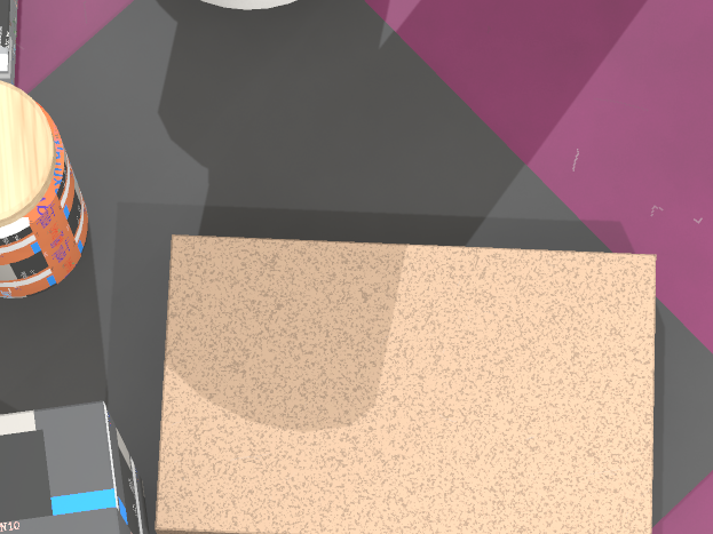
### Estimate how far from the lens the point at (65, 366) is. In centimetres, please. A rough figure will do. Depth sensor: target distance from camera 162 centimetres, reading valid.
162 centimetres.

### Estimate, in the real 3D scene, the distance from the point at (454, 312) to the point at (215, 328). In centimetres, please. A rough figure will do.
14 centimetres.

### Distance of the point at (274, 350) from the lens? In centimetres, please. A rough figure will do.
157 centimetres.

